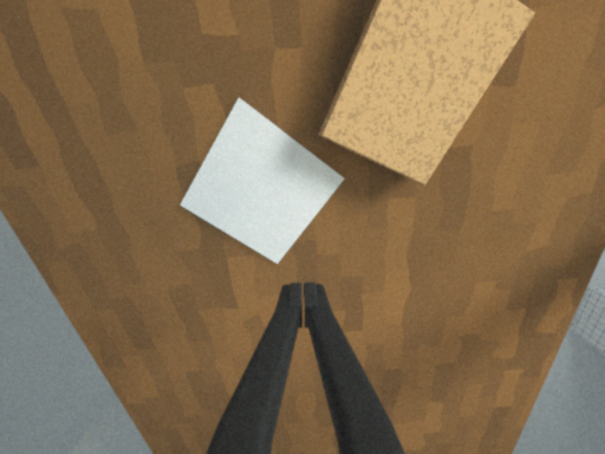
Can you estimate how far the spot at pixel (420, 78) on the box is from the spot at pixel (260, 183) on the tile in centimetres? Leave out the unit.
13.4
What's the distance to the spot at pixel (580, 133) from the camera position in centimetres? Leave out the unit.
18.7
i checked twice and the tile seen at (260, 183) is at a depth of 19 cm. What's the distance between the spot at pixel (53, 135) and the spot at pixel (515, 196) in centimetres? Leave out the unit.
37.8
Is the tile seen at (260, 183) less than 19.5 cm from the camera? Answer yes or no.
yes
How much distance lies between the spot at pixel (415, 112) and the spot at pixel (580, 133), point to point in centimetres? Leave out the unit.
14.7
